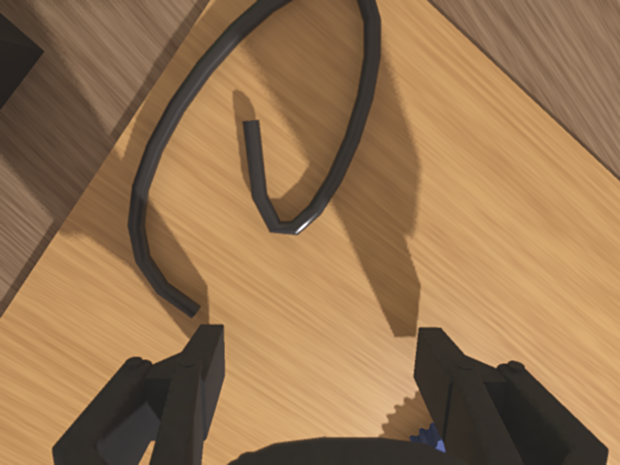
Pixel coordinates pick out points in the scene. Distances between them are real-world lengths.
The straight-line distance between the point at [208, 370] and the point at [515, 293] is 11.2 cm.
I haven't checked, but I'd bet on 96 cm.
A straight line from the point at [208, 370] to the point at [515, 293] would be 11.2 cm long.
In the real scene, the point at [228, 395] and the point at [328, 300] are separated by 5.5 cm, point to point.
